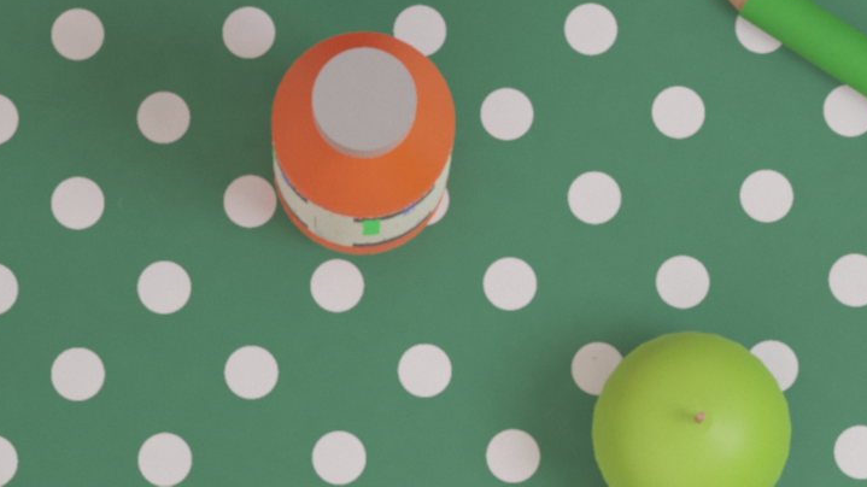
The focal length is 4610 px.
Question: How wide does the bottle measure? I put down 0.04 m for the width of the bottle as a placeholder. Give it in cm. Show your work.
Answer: Distance from the camera ≈ 135.5 cm
Edges: (273, 142), (452, 142)
Size in pixels = 452 − 273 = 179 px
Actual size = distance from the camera × size in pixels ÷ focal length = 135.5 × 179 ÷ 4610 = 5.3 cm
